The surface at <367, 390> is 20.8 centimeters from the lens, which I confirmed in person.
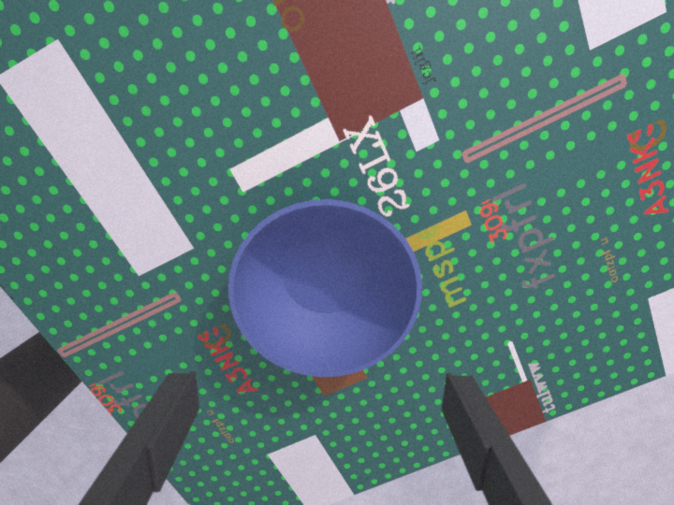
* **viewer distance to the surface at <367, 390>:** 20.8 centimeters
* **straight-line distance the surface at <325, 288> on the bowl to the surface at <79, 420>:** 98.4 centimeters
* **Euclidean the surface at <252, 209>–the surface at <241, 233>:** 1.3 centimeters
